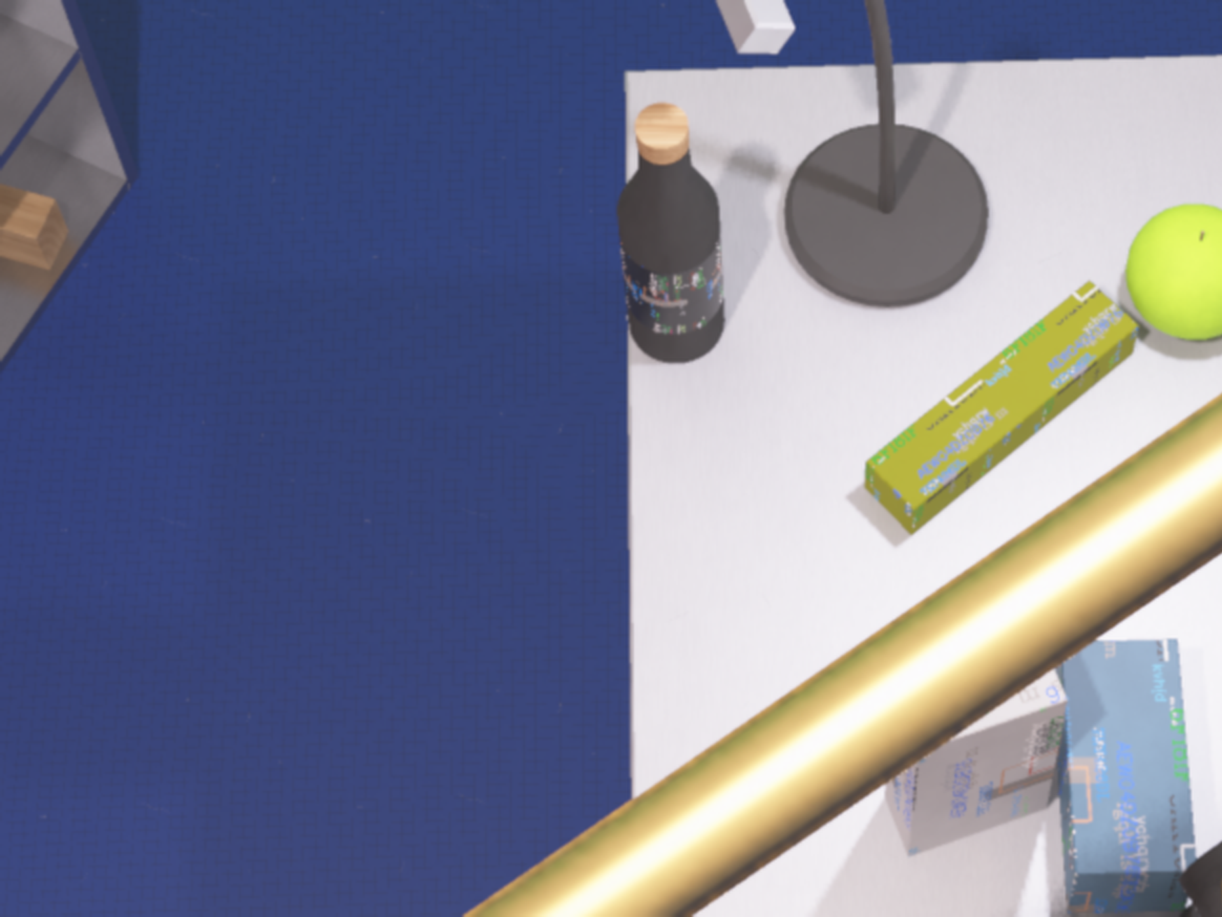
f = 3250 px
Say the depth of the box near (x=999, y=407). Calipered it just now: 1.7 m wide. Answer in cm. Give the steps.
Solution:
1.7 m can't be right, so I'll go by the picture.
Real size: about 5.2 cm
Edge pixels: (974, 373), (1028, 440)
Size in pixels = sqrt((1028 - 974)^2 + (440 - 373)^2) = 86 px
Depth = focal length * real size / size in pixels = 3250 * 5.2 / 86 = 196.5 cm
